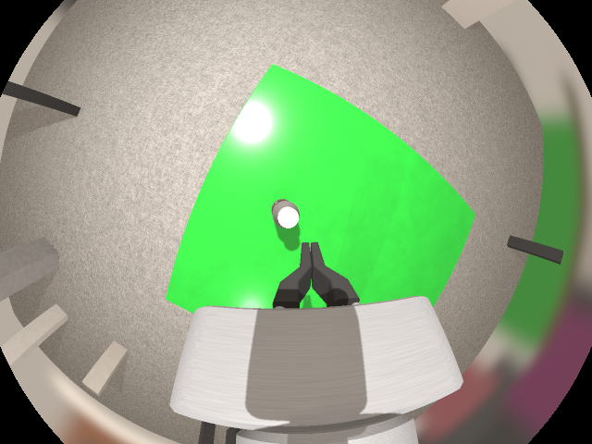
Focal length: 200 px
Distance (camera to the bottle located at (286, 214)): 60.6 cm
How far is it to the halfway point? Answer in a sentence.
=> Going by the figure you gave, it's 30.3 cm.
